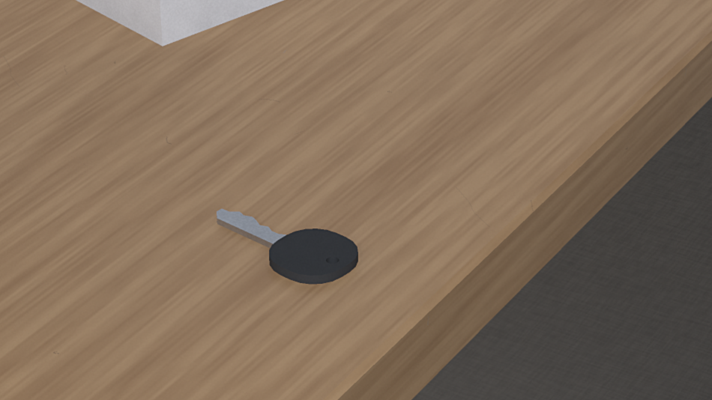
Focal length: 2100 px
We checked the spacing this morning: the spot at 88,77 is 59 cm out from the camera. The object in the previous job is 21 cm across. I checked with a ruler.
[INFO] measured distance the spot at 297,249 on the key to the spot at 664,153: 122 cm
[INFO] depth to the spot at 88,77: 59 cm
